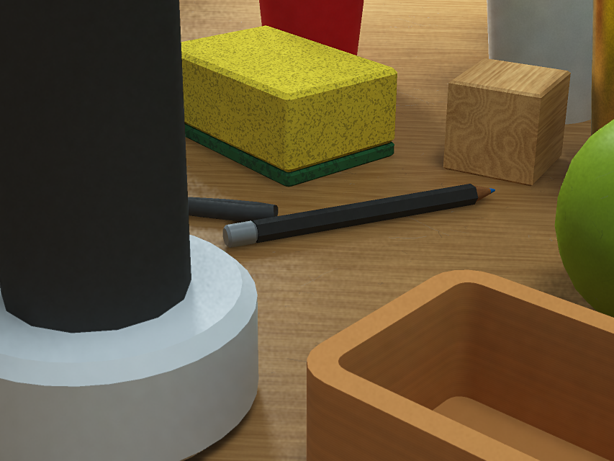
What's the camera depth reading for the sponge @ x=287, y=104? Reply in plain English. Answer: Approximately 43 centimetres.
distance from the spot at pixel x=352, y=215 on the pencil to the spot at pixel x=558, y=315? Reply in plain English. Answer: Somewhere around 14.4 centimetres.
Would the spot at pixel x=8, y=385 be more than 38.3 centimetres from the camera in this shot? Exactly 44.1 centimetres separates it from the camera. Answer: Yep
